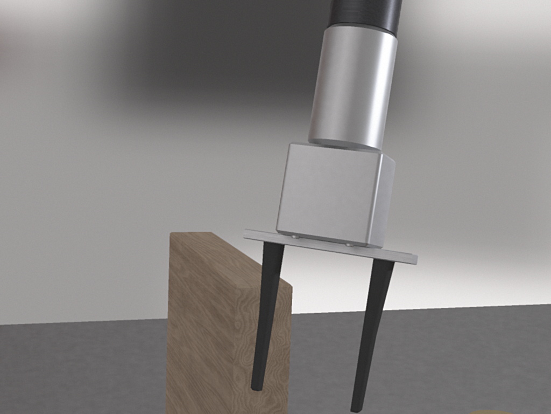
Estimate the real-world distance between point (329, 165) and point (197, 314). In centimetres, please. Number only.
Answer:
143.1
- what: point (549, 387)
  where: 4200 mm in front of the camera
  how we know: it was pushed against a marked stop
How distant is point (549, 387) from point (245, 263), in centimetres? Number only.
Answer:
281.7
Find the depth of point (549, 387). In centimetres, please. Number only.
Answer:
420
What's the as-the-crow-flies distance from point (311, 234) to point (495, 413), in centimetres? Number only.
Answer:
46.2
